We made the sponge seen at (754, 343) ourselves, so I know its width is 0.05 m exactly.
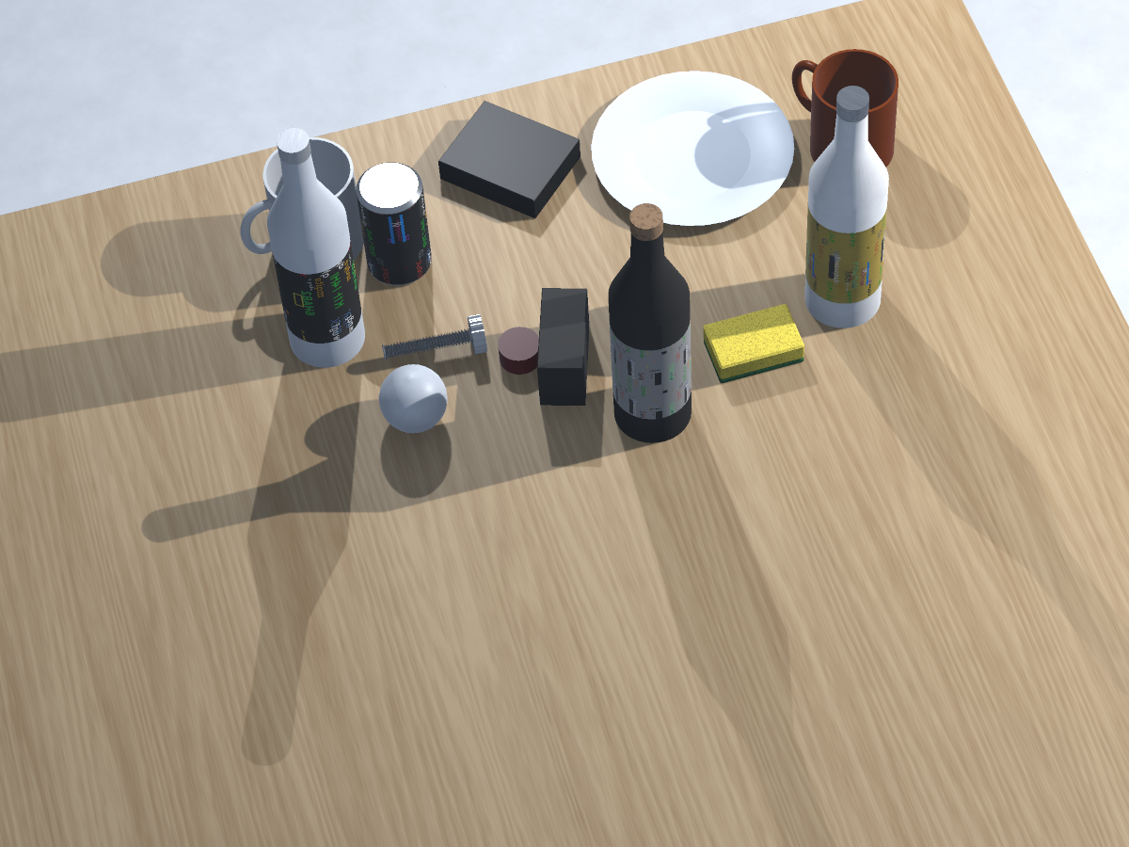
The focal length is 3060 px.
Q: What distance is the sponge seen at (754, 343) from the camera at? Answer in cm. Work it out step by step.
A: Real size: about 5.0 cm, as given
Edges: (746, 314), (761, 372)
Size in the image = sqrt((761 - 746)^2 + (372 - 314)^2) = 60 px
Distance = focal length * real size / size in the image = 3060 * 5.0 / 60 = 255.0 cm
